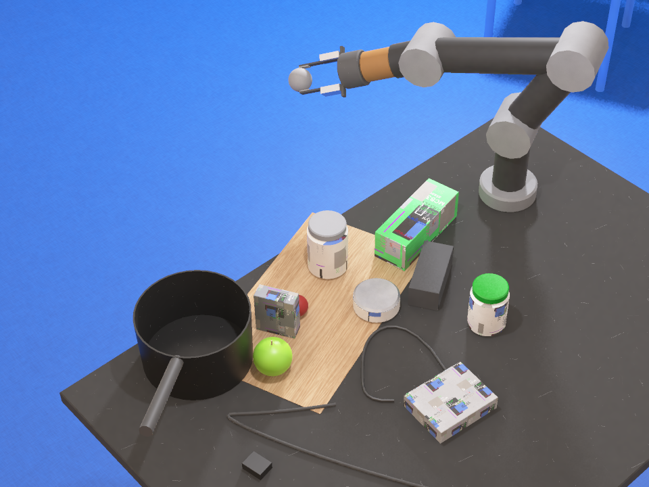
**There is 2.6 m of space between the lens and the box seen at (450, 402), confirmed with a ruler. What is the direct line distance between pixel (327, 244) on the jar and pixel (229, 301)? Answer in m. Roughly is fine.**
0.3 m

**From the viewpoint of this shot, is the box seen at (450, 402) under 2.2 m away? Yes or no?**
No

